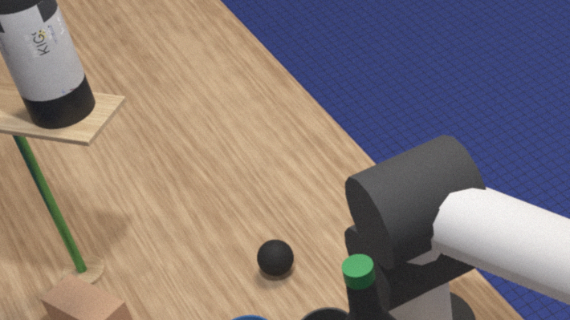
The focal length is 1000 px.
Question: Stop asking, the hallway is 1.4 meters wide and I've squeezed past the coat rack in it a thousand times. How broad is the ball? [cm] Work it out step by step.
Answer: Distance from the camera ≈ 133.9 cm
Opposite edges: (257, 257), (293, 257)
Span in the image = 293 - 257 = 36 px
True span = distance from the camera · span in the image / focal length = 133.9 · 36 / 1000 = 4.8 cm
